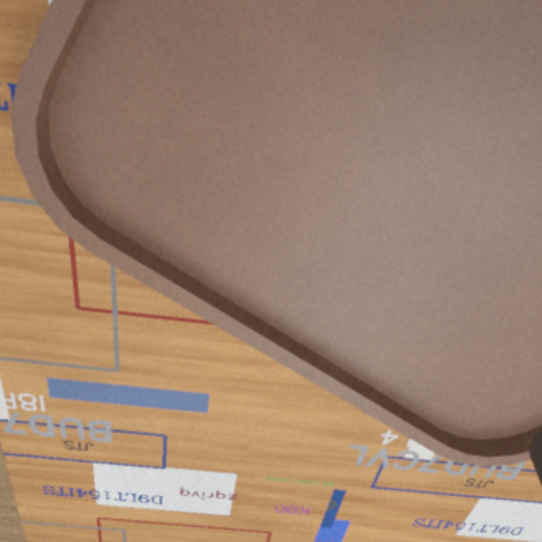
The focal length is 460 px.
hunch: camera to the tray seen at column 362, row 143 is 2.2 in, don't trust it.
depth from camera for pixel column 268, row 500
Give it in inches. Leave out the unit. 8
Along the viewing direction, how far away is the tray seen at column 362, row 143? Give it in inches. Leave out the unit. 4.6
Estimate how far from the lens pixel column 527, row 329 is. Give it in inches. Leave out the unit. 5.8
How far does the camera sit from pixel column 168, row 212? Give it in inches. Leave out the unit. 4.9
